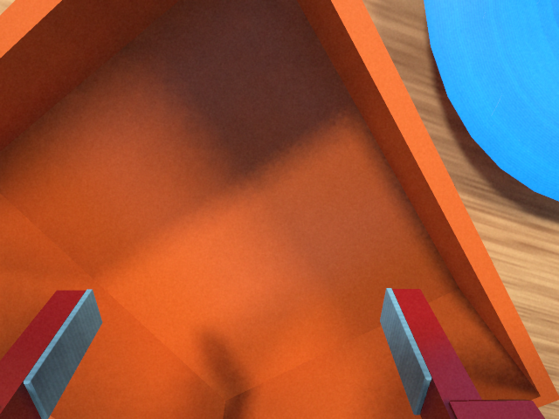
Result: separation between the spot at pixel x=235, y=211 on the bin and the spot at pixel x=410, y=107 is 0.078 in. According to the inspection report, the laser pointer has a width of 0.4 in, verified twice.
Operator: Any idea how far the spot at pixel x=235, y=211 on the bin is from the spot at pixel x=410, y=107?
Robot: It looks closer to 3.9 in, so I'd double-check that 0.078 in.
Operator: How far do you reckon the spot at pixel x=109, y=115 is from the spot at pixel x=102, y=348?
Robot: I'd say 4.1 in.
